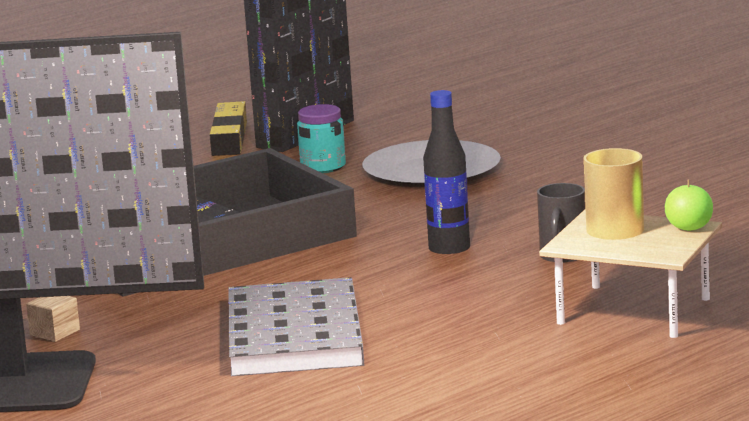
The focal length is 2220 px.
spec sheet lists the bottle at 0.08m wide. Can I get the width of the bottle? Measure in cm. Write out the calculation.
Physical span ≈ 8.0 cm (given)
No estimate is needed, so the answer is 8.0 cm.
